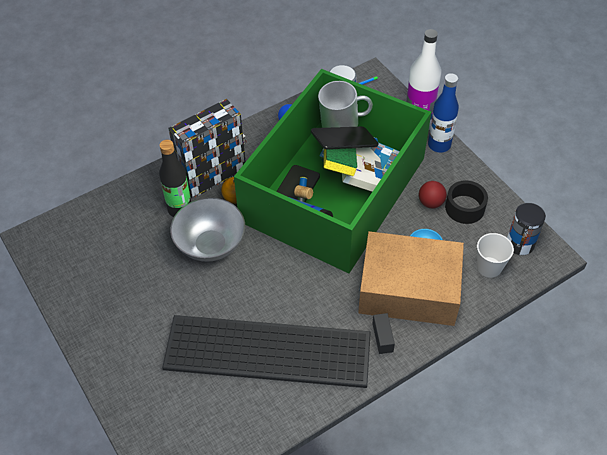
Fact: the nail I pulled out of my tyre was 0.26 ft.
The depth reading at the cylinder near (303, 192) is 6.5 ft.
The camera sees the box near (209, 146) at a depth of 6.4 ft.
